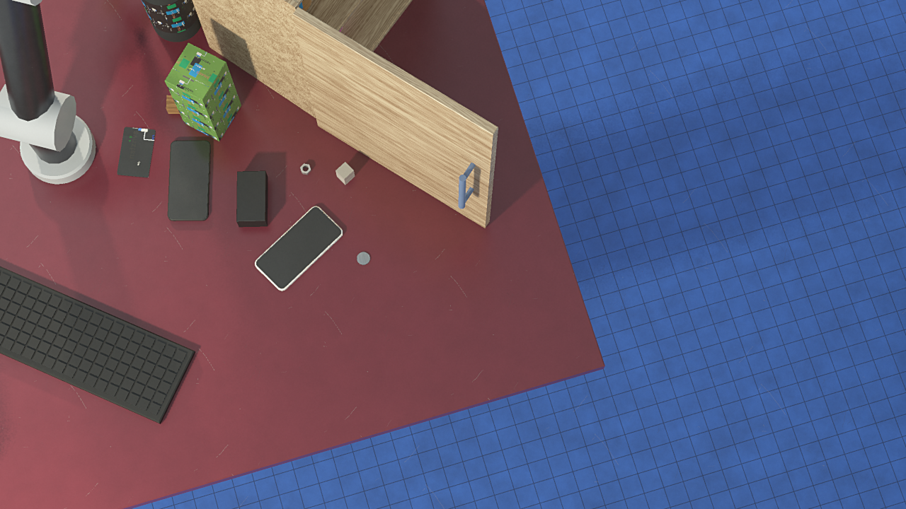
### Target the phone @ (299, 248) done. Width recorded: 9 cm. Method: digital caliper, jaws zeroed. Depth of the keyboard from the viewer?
338 cm

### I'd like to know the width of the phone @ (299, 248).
9 cm

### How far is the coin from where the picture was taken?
345 cm

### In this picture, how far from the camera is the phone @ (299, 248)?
345 cm

